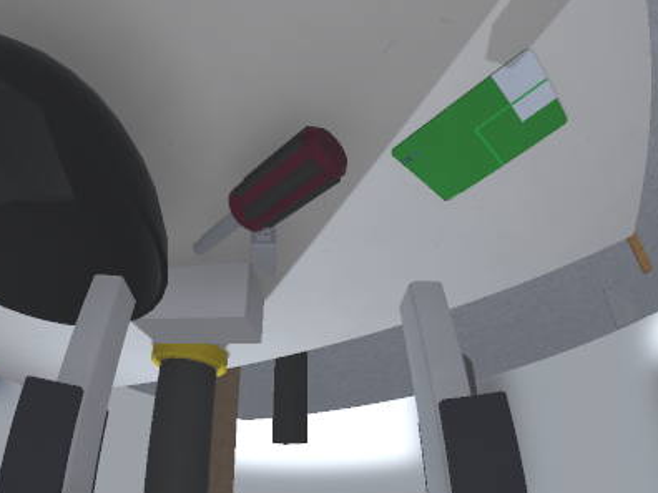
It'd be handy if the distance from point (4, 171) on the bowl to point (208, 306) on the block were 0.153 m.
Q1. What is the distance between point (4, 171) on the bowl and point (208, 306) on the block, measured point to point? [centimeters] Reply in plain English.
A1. I get 16.1 centimetres.

